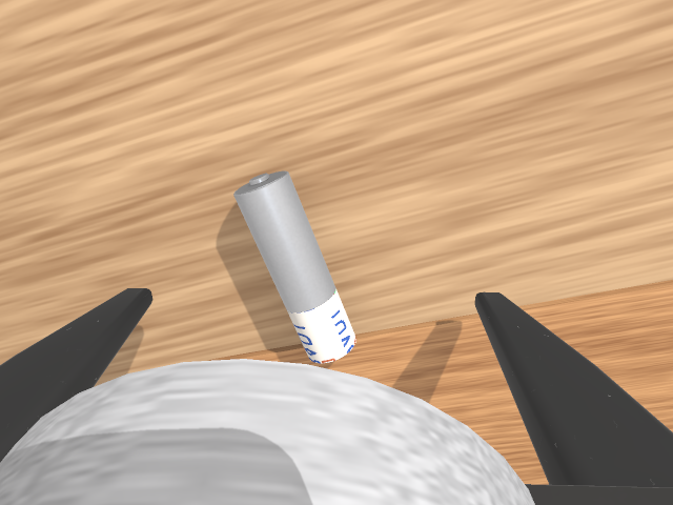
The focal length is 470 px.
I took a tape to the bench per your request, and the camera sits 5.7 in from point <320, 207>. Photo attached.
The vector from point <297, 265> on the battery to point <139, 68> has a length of 2.8 in.
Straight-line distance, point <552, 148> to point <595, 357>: 2.9 in.
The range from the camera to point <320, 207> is 5.7 in.
